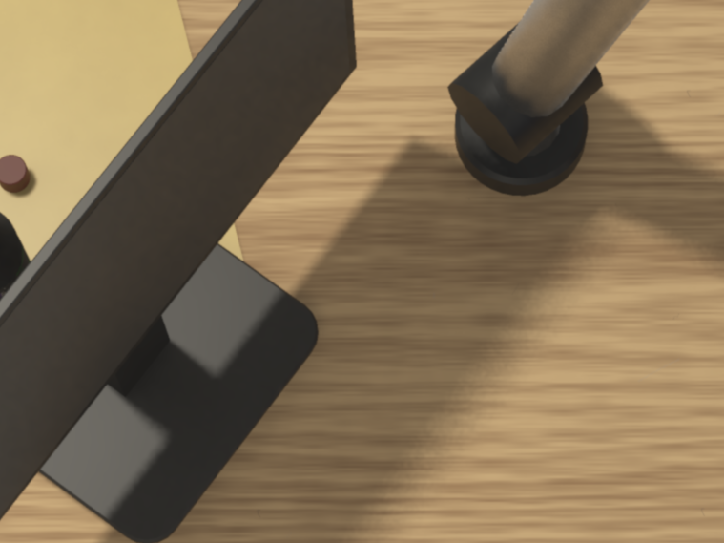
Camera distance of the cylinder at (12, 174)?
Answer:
207 centimetres
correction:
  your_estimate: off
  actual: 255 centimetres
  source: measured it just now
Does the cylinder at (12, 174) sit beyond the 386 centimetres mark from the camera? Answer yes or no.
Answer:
no
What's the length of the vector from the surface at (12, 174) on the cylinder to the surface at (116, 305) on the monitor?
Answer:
36 centimetres
